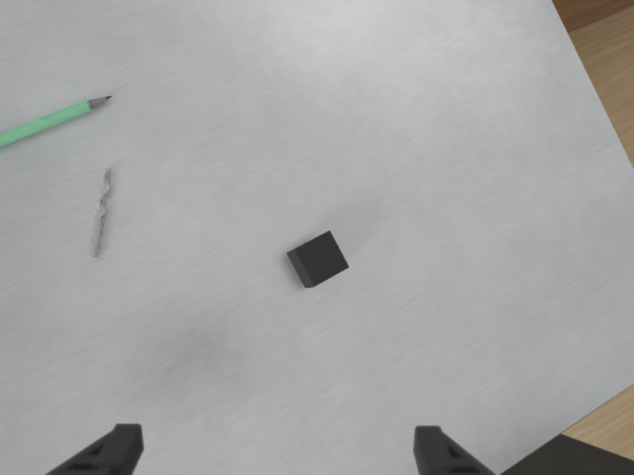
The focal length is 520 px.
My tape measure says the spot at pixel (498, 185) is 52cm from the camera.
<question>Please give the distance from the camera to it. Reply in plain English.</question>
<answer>The camera is 52cm from the spot at pixel (498, 185).</answer>
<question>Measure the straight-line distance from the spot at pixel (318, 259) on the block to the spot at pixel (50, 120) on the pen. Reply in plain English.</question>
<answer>25cm</answer>
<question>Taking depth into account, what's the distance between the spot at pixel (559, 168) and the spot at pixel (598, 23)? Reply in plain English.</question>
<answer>It comes to 178cm.</answer>
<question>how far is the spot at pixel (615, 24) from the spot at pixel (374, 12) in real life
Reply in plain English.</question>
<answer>It comes to 190cm.</answer>
